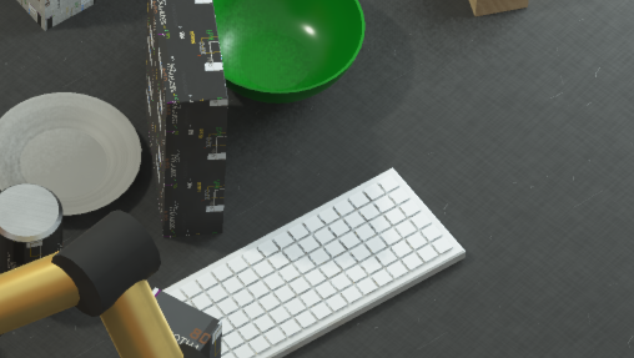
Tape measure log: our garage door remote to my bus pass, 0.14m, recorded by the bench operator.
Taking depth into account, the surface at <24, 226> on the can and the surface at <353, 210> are 0.4m apart.
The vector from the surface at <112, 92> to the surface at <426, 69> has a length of 0.3m.
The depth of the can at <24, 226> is 4.9m.
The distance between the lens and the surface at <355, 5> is 5.2m.
